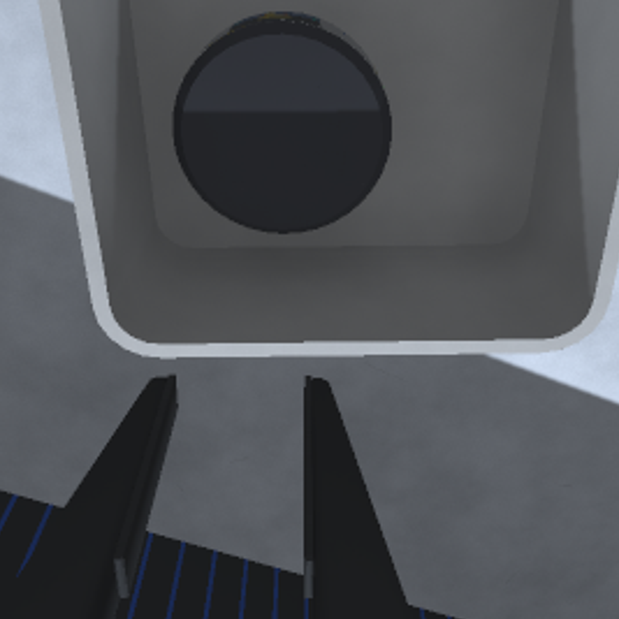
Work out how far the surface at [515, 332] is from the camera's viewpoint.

Along the camera's viewing axis, the surface at [515, 332] is 24.9cm out.

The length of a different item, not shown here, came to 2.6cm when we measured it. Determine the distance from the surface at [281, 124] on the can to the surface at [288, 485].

Measured in 3D, the distance from the surface at [281, 124] on the can to the surface at [288, 485] is 22.9cm.

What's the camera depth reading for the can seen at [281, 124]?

The depth of the can seen at [281, 124] is 24.5cm.

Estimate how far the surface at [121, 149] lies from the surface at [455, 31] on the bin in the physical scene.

The segment joining the surface at [455, 31] on the bin and the surface at [121, 149] has a length of 14.2cm.

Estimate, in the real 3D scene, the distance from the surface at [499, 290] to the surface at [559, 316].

Measured point to point, the surface at [499, 290] and the surface at [559, 316] are 3cm apart.

